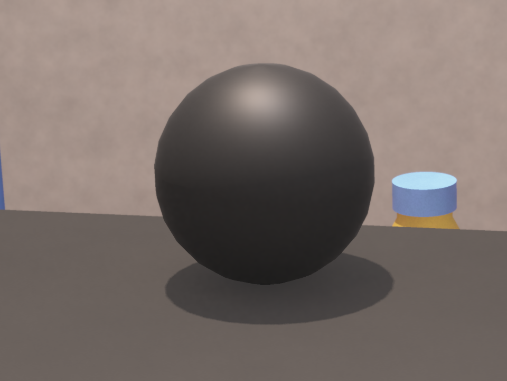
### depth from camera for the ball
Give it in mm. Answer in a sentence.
Relative to the camera, the ball sits at a depth of 491 millimeters.

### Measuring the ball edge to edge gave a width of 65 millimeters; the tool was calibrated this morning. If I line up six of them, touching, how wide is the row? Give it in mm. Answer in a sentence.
Going by the figure you gave, it's 390 millimeters.

